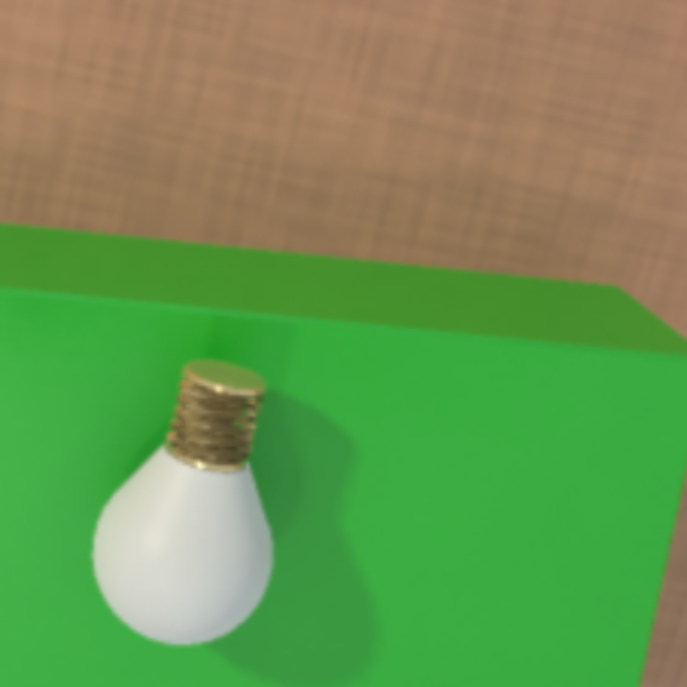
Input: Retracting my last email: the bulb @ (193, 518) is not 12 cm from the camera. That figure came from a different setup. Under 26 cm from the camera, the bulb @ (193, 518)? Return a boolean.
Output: True
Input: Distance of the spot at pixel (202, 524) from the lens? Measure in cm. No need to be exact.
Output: 19
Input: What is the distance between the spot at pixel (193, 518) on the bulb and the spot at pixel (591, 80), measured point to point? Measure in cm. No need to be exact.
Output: 11
